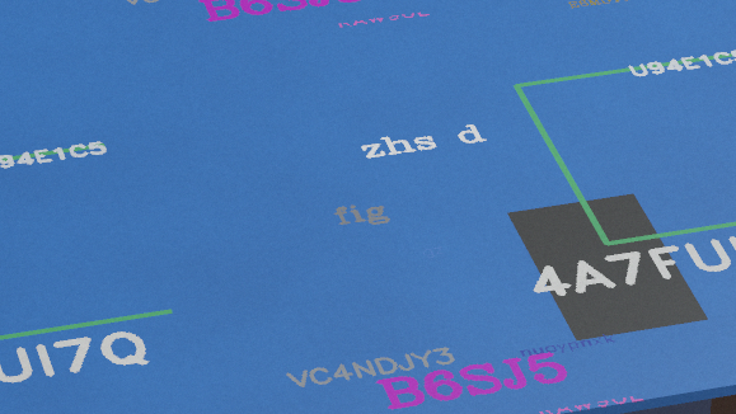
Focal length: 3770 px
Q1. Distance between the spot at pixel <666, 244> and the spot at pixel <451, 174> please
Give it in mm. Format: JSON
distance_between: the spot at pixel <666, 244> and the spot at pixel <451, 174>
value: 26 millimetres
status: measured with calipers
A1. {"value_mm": 26}

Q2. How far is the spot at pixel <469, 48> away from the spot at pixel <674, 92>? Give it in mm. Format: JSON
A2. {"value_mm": 24}

